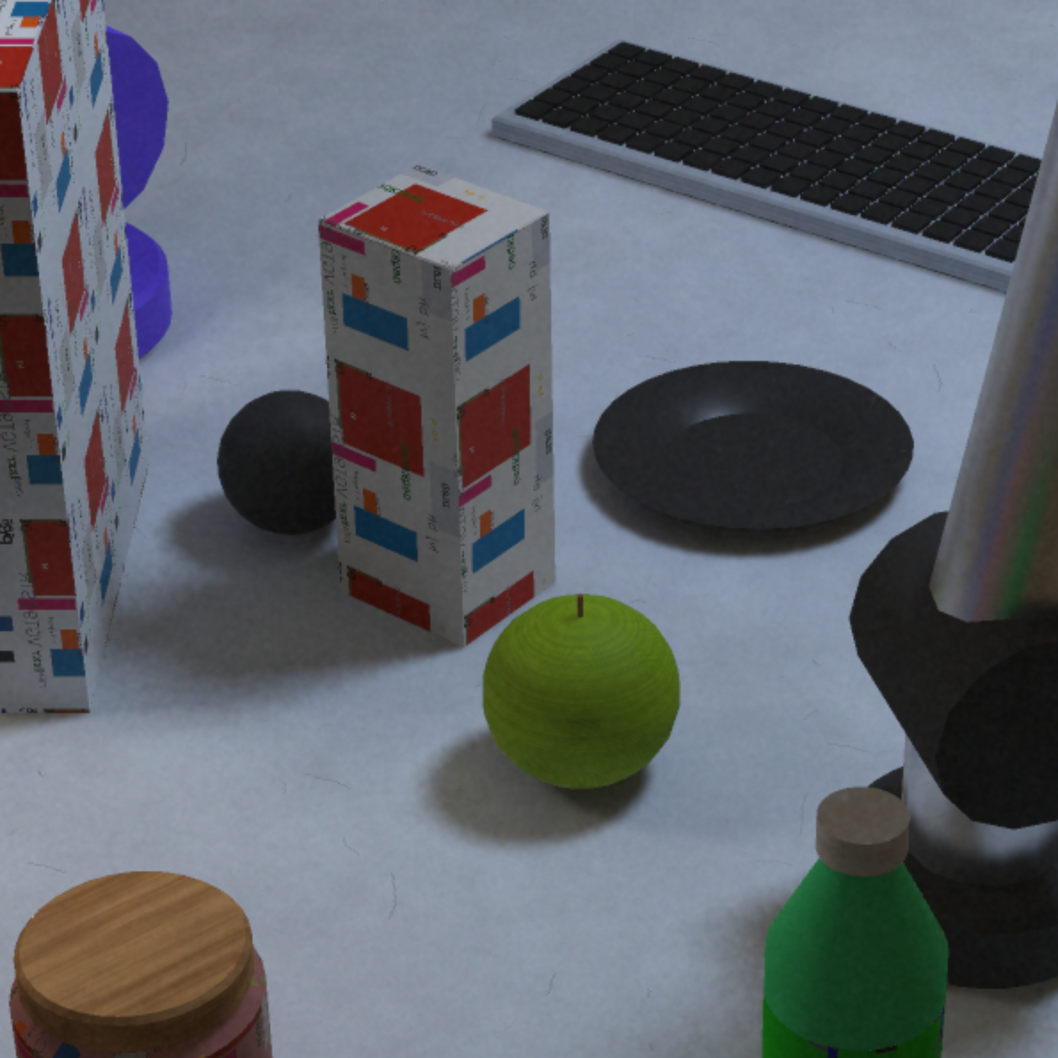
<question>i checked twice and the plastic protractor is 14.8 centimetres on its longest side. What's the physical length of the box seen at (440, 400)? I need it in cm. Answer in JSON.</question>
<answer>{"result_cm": 20.6}</answer>
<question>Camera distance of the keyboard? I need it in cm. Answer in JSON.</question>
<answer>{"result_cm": 179}</answer>
